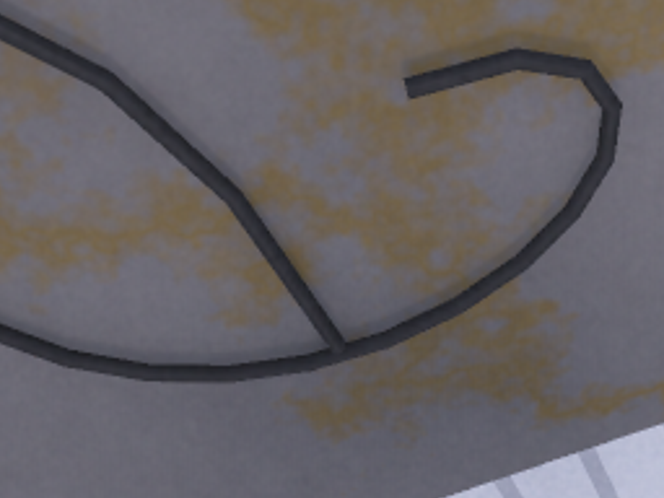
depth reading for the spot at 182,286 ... 22.9cm
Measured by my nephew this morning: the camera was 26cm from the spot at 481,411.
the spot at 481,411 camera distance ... 26cm
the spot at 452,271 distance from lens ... 23.1cm
